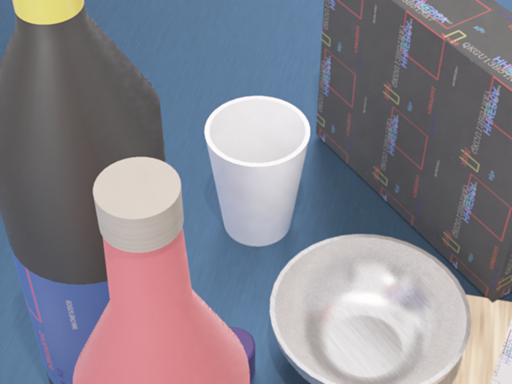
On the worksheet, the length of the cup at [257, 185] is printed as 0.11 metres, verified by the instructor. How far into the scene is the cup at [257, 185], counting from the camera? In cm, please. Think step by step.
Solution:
Real span ~ 11.0 cm, as given
Edges: (250, 96), (280, 239)
Apparent span = sqrt((280 - 250)**2 + (239 - 96)**2) = 146 px
Focal length ~ 930 px
Distance from the camera = focal length * real span / apparent span = 930 * 11.0 / 146 = 70.1 cm
